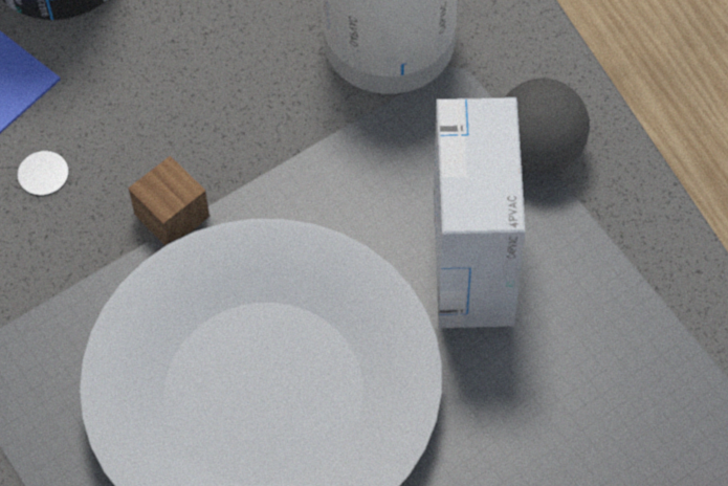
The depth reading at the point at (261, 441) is 84 cm.
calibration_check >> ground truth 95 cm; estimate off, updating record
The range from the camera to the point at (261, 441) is 95 cm.
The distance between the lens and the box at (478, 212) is 90 cm.
